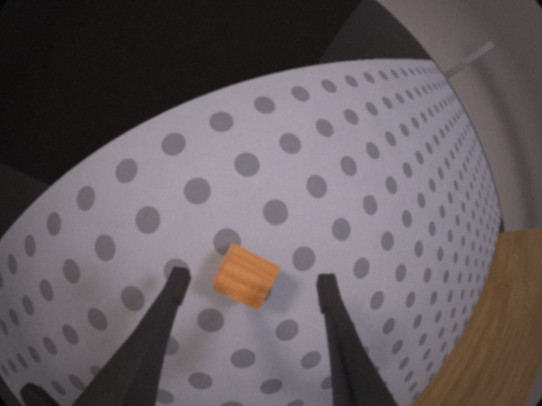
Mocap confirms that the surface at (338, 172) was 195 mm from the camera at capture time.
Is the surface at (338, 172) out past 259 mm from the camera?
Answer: no
